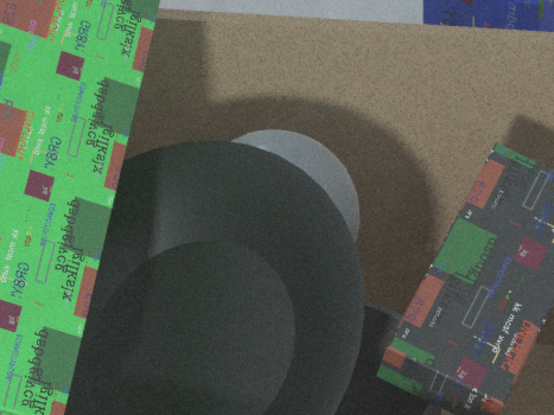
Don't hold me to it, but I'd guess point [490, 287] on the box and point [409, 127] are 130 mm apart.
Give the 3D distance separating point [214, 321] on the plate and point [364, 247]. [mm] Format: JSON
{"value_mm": 164}
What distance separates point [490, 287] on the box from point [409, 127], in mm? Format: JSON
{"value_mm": 123}
